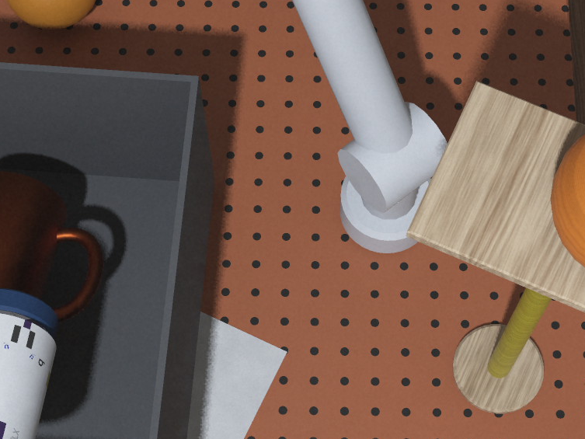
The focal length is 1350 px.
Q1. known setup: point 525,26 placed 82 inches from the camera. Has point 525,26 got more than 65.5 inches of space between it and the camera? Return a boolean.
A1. true

